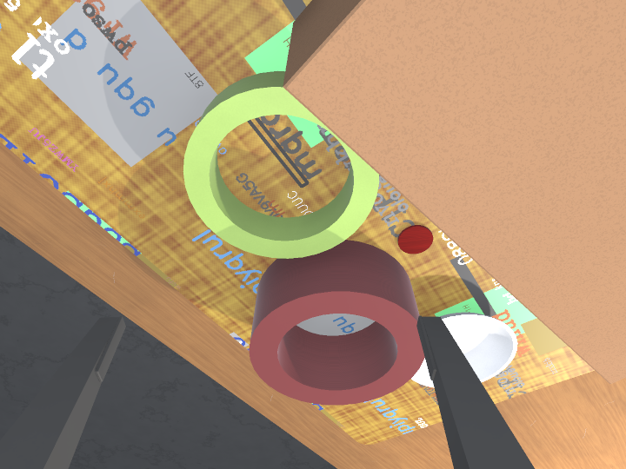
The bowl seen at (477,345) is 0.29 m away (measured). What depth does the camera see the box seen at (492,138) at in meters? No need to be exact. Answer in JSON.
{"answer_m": 0.12}
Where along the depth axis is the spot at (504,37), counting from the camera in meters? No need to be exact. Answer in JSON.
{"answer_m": 0.11}
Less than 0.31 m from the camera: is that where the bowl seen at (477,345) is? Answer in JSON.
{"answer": true}
